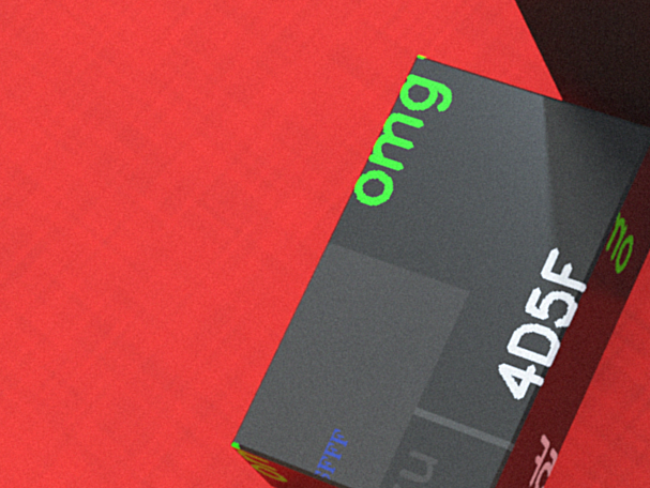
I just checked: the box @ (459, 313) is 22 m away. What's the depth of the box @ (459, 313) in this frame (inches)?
22 m can't be right. It looks like about 22.3 inches.
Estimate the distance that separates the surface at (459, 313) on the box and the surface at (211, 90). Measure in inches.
Roughly 4.1 inches
